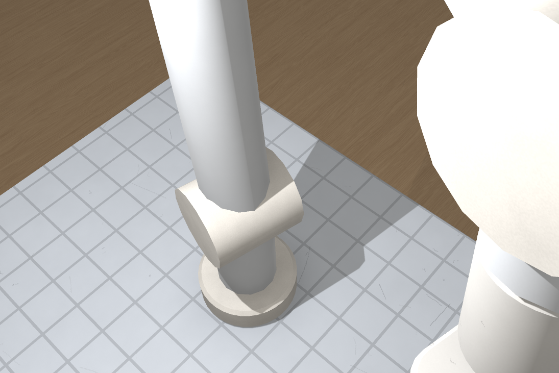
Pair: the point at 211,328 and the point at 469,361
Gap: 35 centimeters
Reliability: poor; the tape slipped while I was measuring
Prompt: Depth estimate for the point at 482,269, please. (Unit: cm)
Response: 22.3 centimeters

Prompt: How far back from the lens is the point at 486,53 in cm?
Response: 15.5 centimeters

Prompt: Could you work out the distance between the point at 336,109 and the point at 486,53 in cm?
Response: 167.9 centimeters

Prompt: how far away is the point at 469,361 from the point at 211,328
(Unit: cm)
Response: 42.4 centimeters

